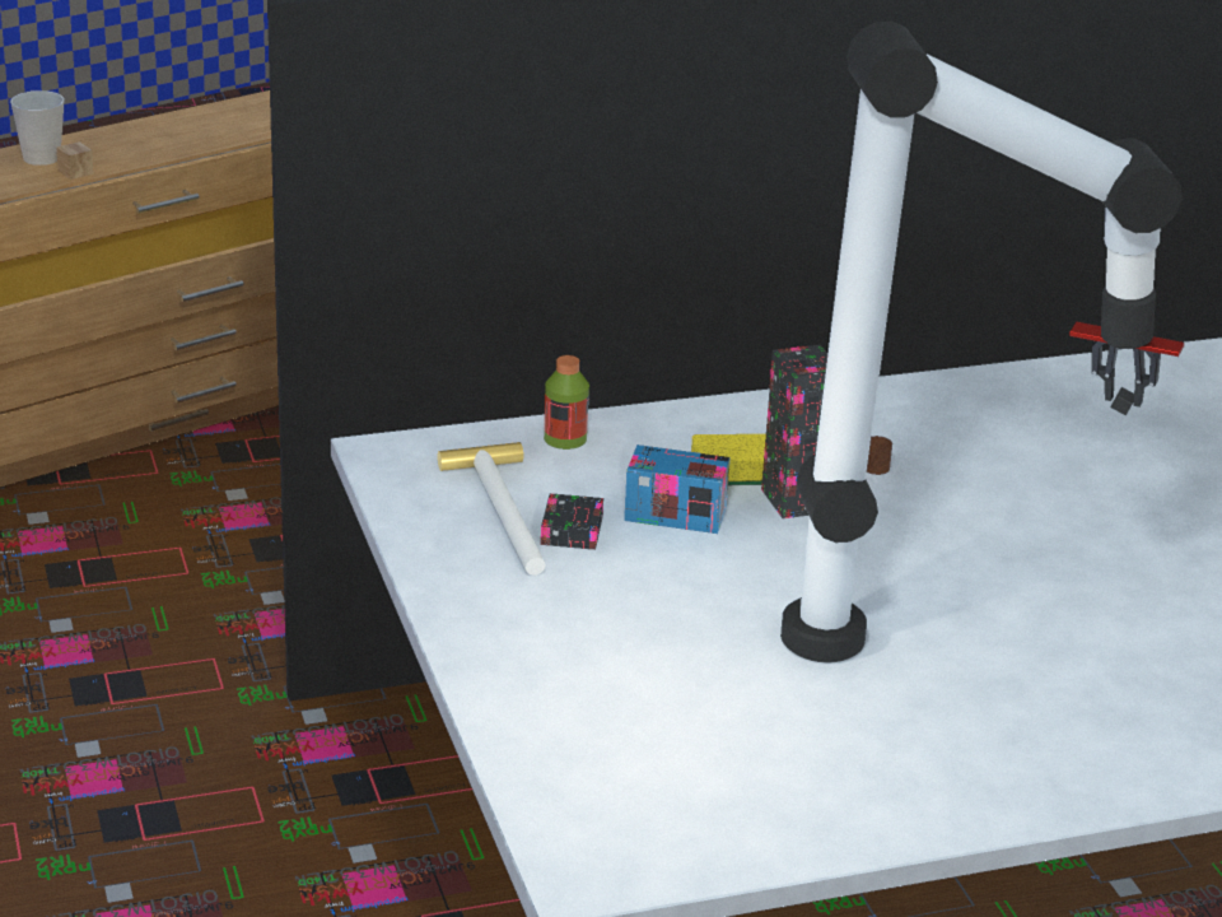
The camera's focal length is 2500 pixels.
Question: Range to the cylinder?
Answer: 3.29 m.

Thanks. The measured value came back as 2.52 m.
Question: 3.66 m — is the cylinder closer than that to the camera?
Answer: Yep.

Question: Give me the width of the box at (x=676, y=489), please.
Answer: 0.1 m.

